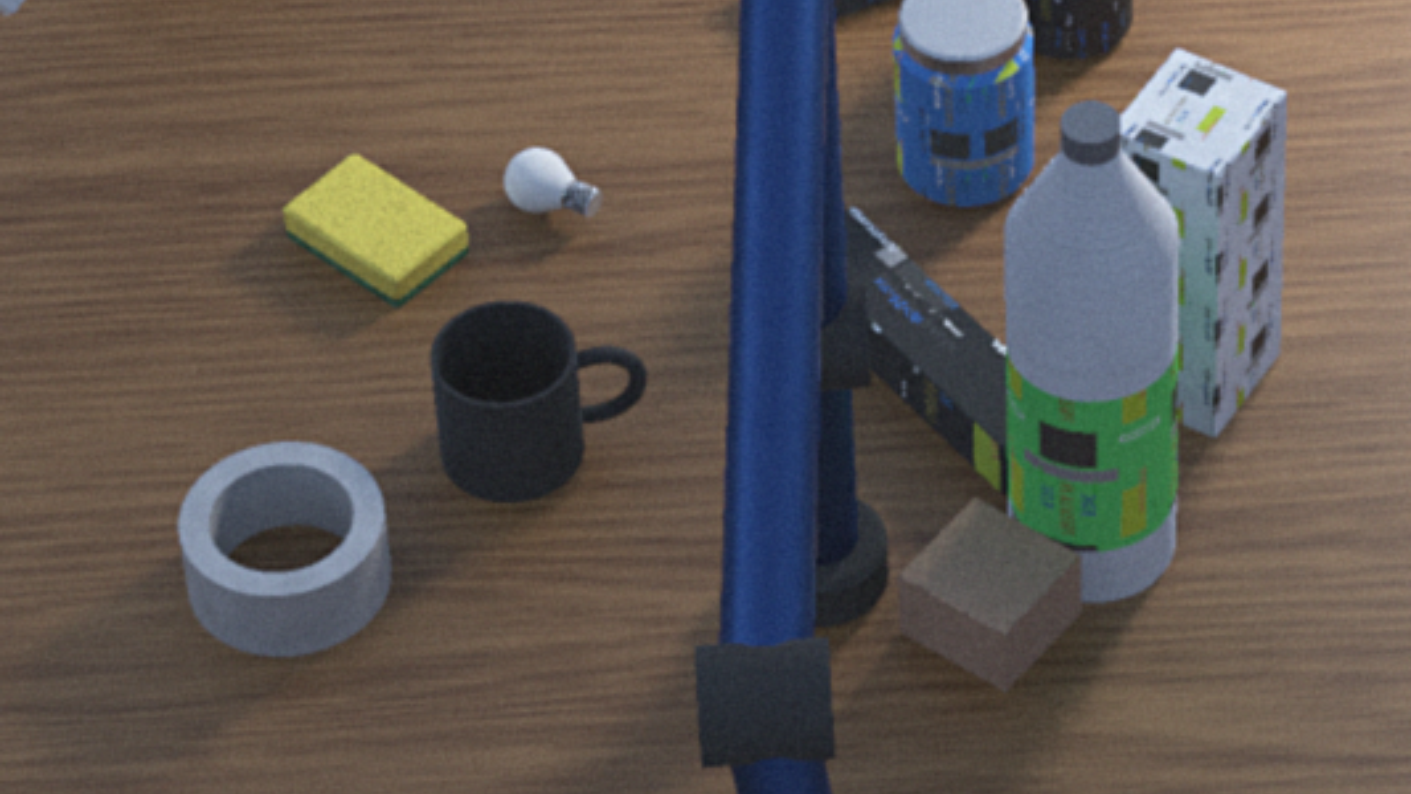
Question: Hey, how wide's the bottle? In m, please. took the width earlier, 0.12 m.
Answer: 0.12 m.

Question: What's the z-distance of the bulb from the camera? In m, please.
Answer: About 4.81 m.

